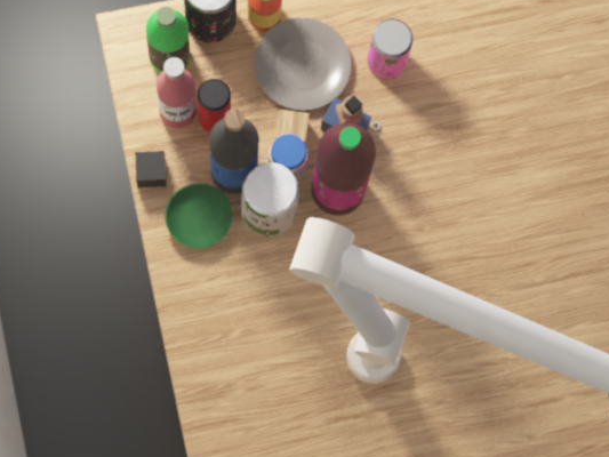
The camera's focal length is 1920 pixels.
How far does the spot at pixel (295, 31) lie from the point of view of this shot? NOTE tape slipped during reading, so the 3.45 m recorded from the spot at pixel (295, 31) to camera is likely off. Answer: About 3.17 m.
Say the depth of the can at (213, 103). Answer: 3 m, roughly.
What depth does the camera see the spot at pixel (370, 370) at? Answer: I'd estimate 3.02 m.
